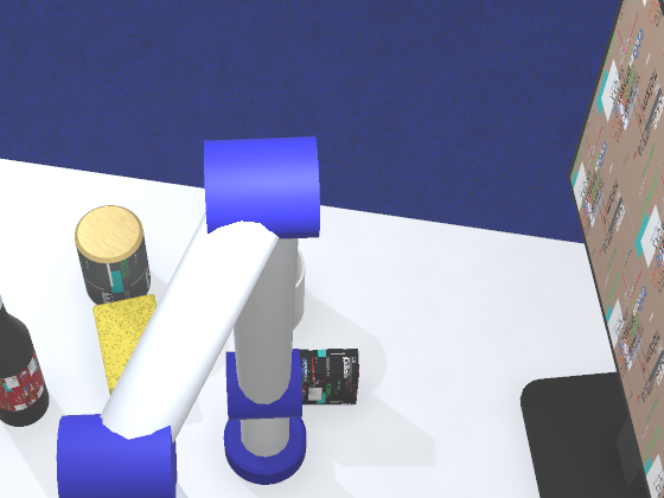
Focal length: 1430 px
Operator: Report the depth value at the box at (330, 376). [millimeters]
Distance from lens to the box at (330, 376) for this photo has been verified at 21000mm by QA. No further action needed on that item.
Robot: I think there's been a mix-up: it looks like 1488mm, not 21000mm.
